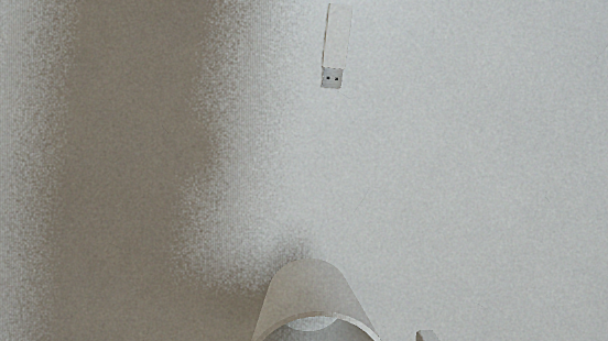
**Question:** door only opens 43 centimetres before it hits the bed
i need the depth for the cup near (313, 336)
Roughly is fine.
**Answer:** 40 centimetres

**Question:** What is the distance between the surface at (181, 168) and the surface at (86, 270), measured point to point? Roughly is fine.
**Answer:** 10 centimetres

